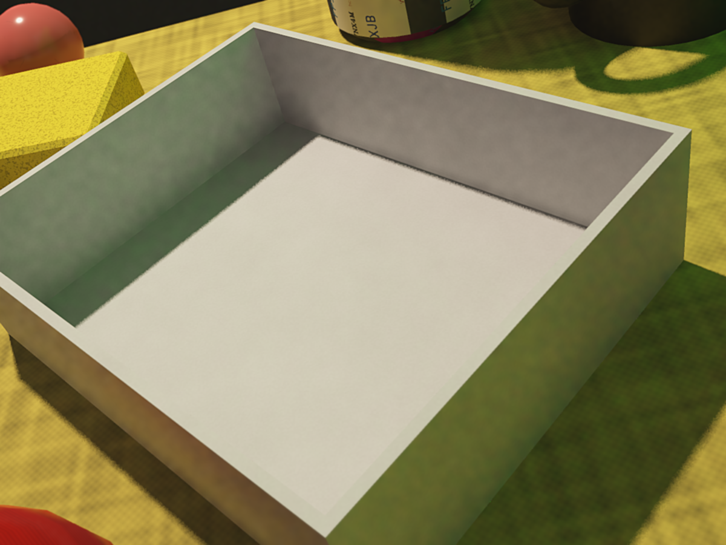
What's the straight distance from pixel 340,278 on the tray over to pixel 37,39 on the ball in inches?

Estimated: 8.4 in.

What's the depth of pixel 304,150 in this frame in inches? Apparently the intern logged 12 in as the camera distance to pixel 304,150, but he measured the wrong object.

It's about 12.3 in away.

